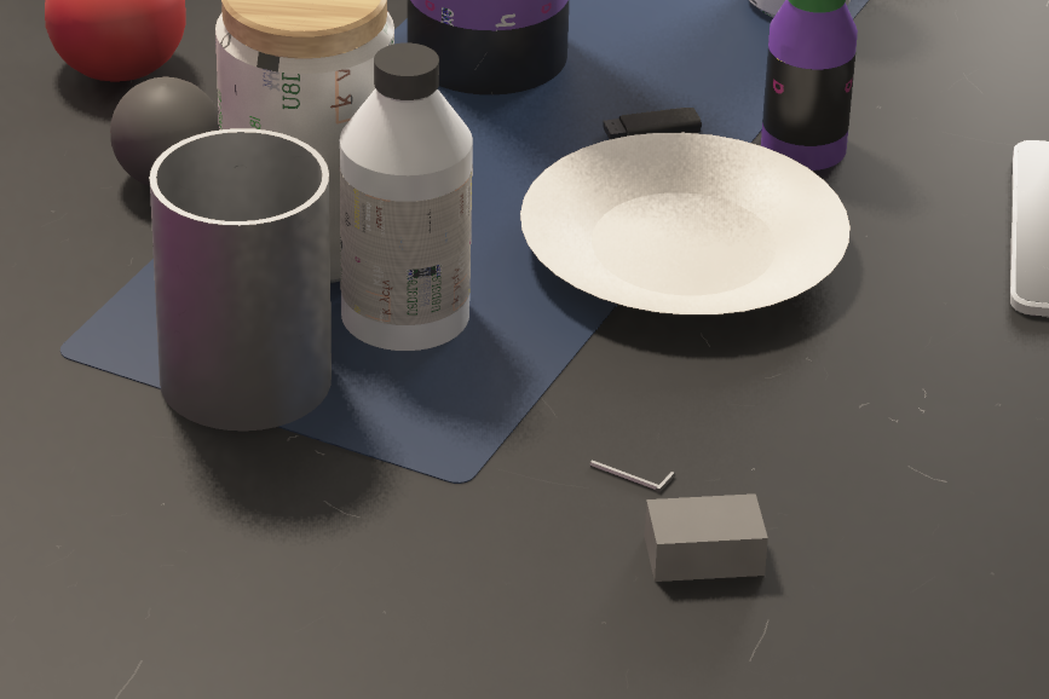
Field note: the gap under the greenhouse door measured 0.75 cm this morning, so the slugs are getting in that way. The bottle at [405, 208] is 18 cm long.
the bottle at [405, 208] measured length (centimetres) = 18
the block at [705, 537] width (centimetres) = 4
